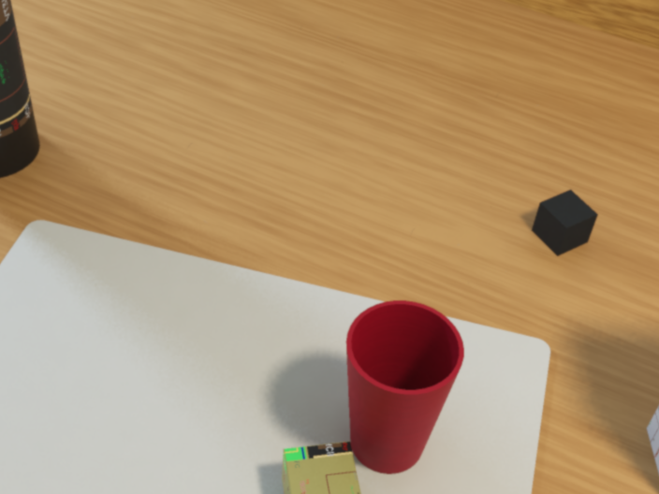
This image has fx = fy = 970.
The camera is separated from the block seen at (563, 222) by 74.5 cm.
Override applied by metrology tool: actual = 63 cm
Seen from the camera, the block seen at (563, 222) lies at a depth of 63 cm.
